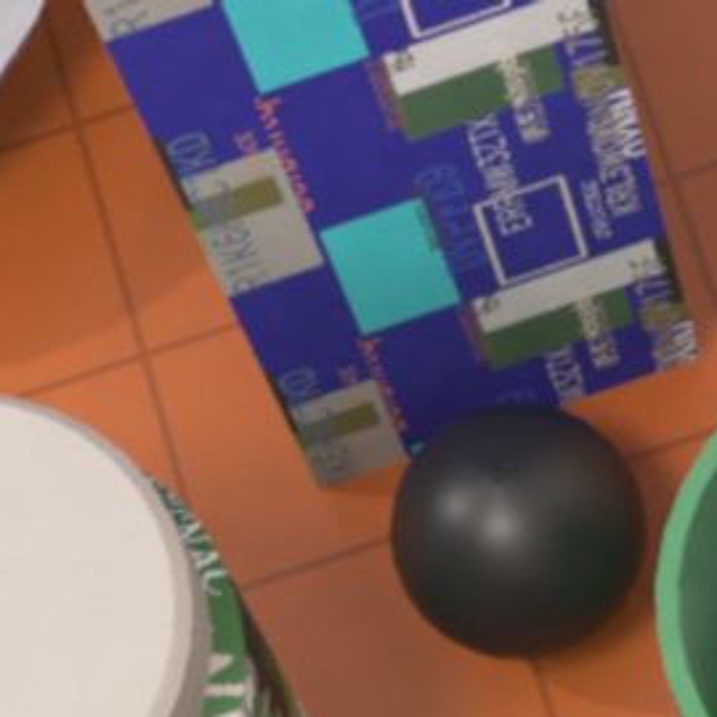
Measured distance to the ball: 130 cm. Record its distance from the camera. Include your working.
Depth ≈ 130.0 cm (as stated)
So the depth is 130.0 cm.
